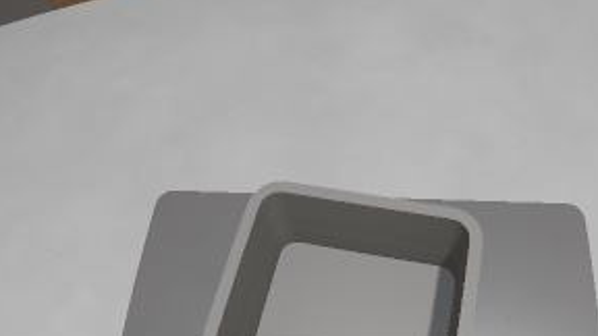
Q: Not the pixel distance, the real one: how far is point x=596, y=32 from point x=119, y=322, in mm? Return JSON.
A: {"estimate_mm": 378}
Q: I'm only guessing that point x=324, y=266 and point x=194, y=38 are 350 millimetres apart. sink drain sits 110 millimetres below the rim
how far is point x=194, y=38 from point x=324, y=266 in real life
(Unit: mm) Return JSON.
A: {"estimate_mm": 215}
